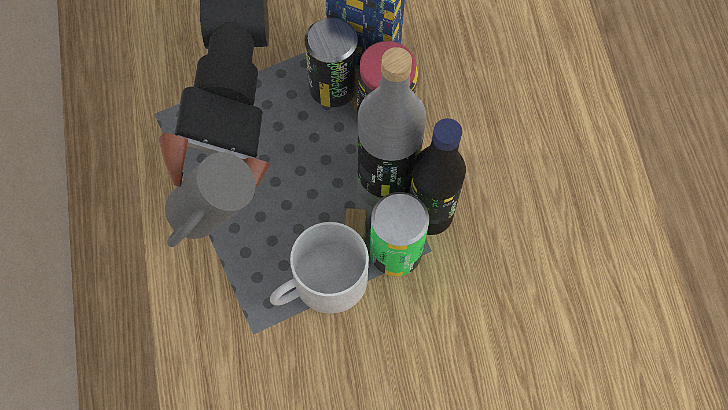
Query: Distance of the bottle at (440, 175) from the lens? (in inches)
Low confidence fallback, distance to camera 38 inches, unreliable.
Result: 37.6
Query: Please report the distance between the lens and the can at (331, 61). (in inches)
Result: 41.8
